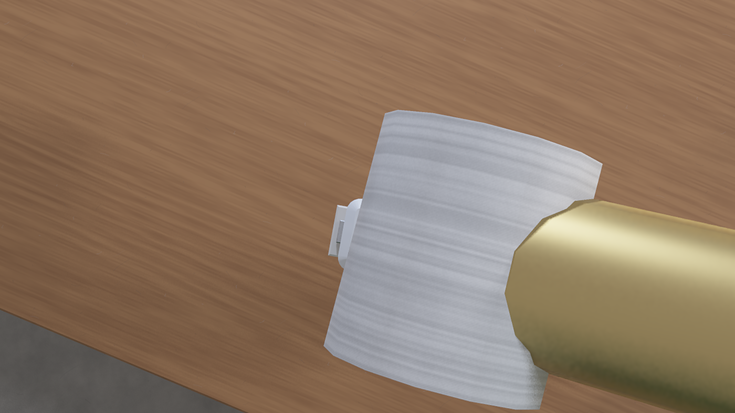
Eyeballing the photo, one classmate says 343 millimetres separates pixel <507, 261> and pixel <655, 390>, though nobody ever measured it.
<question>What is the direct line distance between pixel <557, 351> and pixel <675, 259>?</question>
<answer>47 millimetres</answer>
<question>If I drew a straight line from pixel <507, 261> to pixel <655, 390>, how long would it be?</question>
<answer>60 millimetres</answer>
